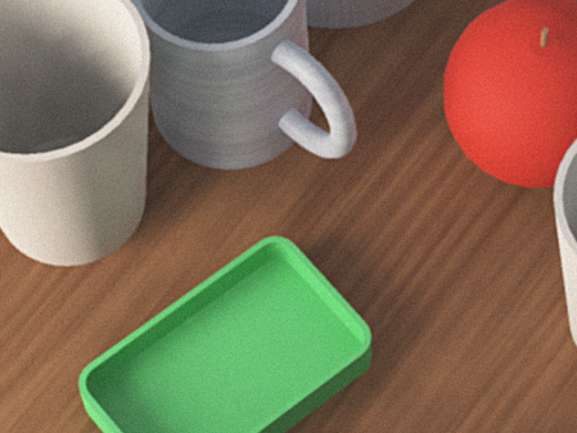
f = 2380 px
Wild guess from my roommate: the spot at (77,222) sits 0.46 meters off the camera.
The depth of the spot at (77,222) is 0.922 meters.
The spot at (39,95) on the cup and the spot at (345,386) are 0.169 meters apart.
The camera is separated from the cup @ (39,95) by 0.961 meters.
